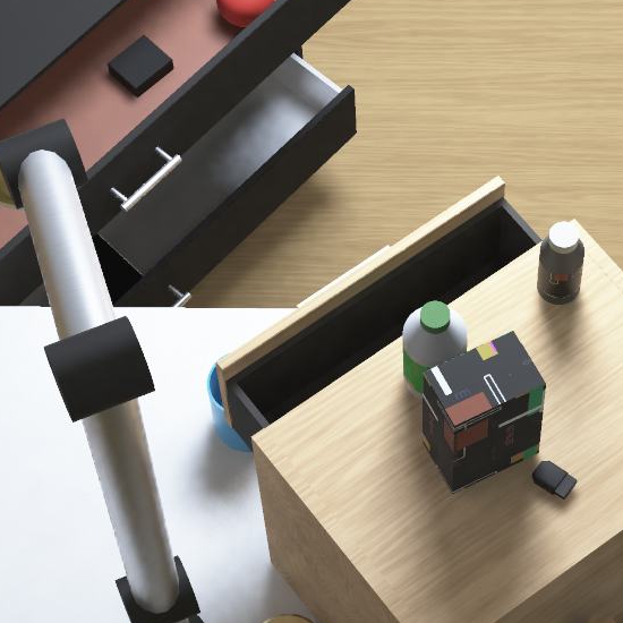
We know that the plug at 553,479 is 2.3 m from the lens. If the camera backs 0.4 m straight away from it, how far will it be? 2.7 m
